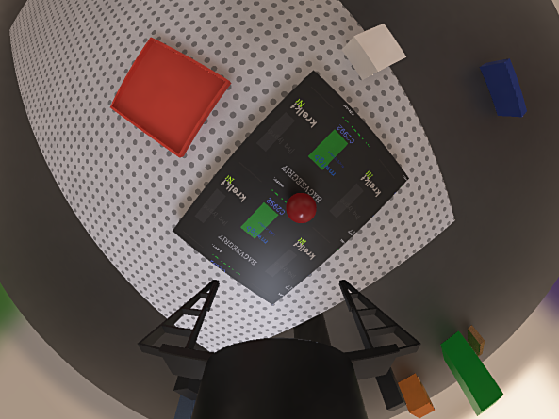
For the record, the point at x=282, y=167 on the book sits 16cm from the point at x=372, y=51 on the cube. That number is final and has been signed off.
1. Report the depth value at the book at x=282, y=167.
Relative to the camera, the book at x=282, y=167 sits at a depth of 23cm.
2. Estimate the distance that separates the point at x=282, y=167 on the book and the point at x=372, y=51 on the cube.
Straight-line distance, the point at x=282, y=167 on the book to the point at x=372, y=51 on the cube: 16cm.
